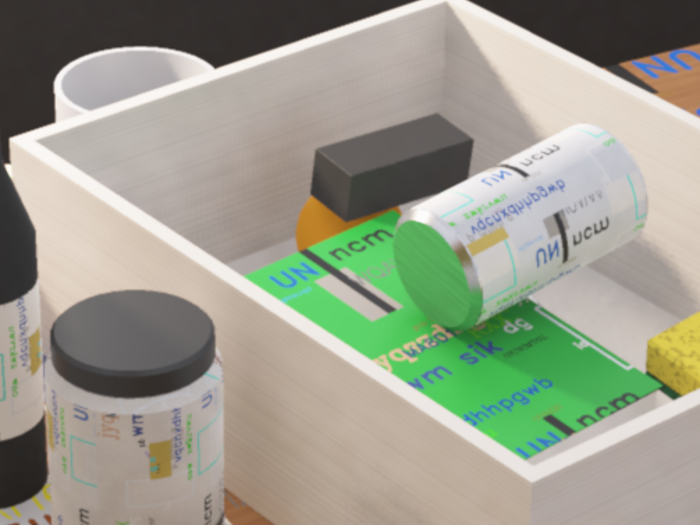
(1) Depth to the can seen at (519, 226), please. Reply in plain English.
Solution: Around 1.41 m.
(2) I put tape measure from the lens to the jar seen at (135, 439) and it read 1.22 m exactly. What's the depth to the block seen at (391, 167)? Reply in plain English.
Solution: 1.44 m.
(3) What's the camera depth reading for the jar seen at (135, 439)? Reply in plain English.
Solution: It's 1.22 m away.
